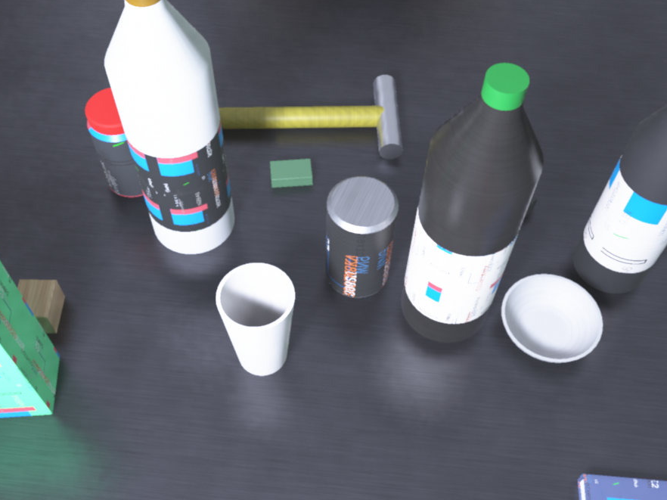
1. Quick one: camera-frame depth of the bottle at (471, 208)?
58.6 centimeters
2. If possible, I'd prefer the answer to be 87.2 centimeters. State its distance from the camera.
58.6 centimeters
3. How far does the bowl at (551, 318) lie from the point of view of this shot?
77.9 centimeters
